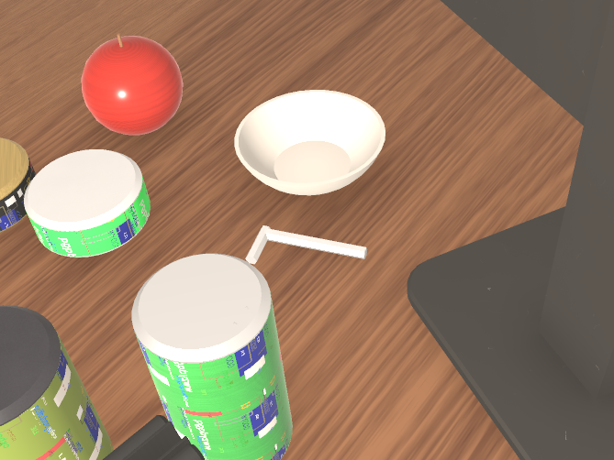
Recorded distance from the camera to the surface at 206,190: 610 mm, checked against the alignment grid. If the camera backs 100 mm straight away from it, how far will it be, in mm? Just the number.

710

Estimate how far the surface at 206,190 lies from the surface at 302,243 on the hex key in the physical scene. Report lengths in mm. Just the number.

99

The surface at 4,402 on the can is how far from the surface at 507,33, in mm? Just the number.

326

